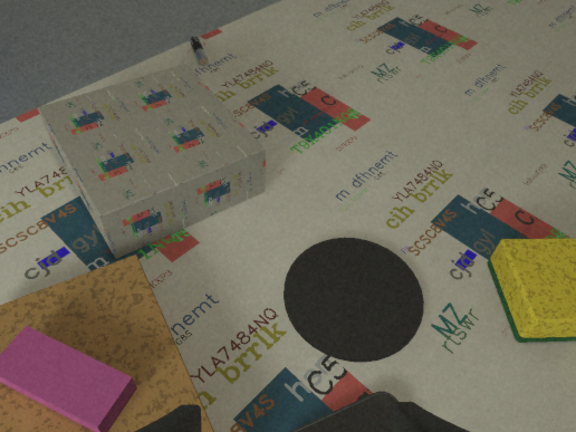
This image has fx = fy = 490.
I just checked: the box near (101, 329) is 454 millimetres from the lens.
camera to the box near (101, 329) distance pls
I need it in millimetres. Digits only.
454
